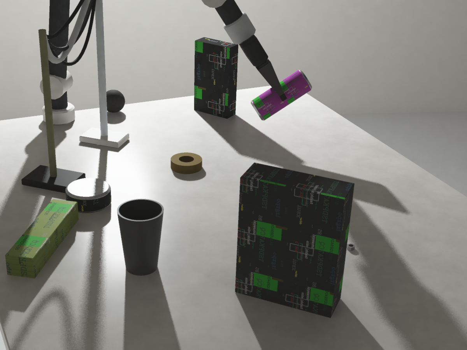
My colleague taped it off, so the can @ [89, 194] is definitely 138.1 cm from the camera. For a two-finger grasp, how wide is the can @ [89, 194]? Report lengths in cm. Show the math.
Distance ~ 138.1 cm (as stated)
Edges: (65, 195), (111, 195)
Size in the image = 111 - 65 = 46 px
Focal length ~ 750 px
Physical size = distance * size in the image / focal length = 138.1 * 46 / 750 = 8.5 cm
